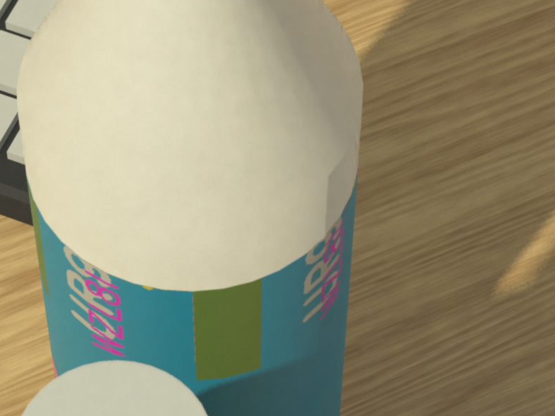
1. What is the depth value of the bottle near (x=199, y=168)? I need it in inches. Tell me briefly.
Close to 15.7in.
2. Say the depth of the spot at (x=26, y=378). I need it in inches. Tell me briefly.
It's roughly 21.7in from the lens.
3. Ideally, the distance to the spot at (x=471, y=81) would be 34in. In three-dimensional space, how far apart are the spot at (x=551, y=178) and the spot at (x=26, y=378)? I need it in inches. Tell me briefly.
Around 5.8in, point to point.
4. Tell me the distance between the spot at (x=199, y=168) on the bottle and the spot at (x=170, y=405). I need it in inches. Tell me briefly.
roughly 2.8in
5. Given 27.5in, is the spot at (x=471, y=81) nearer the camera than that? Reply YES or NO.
YES
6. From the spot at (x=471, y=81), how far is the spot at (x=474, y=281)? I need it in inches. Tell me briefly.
About 2.5in, straight-line.
